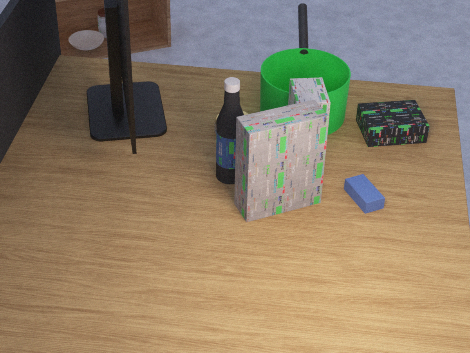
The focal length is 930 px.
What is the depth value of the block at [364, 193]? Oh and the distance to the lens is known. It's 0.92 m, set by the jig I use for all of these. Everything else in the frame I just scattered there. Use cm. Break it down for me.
Distance from the camera ≈ 92.0 cm (from the question)
There's nothing to calculate: the depth is 92.0 cm.
